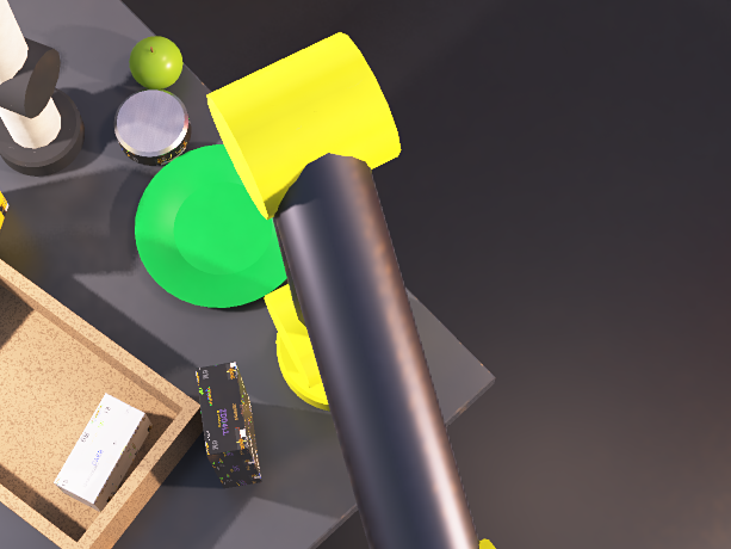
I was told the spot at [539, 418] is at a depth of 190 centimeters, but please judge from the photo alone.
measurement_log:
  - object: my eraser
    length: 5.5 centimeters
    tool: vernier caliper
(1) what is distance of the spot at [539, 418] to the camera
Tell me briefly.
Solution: Approximately 269.2 centimeters.
